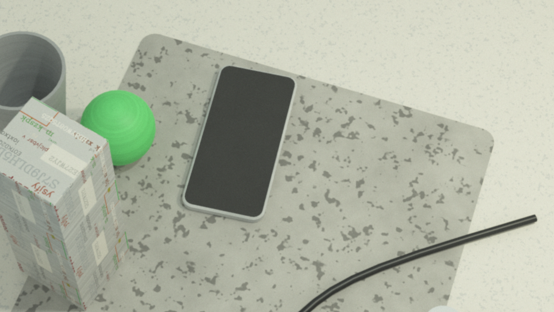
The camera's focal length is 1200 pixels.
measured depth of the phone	1.08 meters
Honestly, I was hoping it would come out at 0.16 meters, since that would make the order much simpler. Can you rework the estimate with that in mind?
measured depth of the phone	1.08 meters
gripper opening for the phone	0.08 meters
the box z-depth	0.85 meters
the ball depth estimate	1.03 meters
